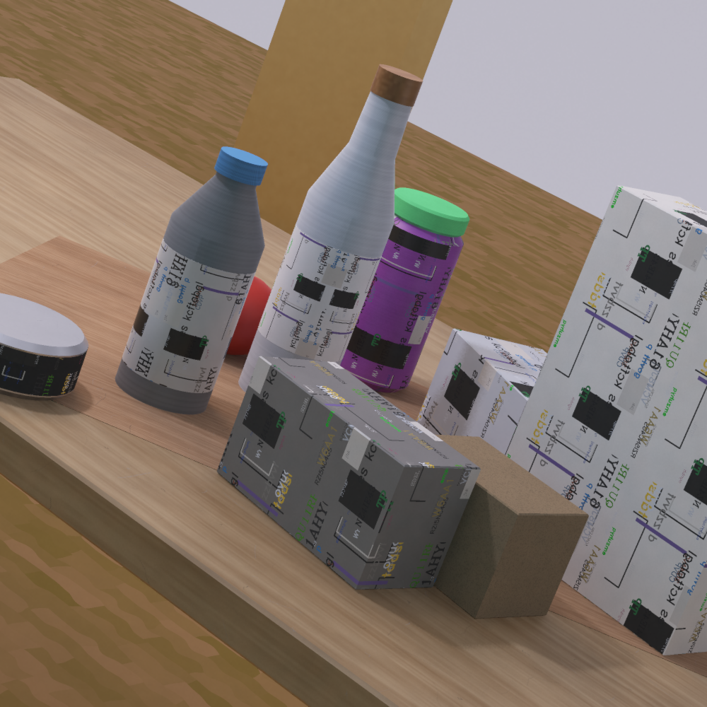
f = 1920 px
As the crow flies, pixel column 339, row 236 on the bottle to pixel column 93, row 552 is 1336mm.
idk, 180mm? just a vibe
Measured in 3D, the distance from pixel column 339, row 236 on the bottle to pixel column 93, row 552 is 1336mm.
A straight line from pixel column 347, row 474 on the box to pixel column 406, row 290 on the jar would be 331mm long.
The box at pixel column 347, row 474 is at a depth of 1036mm.
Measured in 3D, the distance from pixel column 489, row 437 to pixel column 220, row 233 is 233mm.
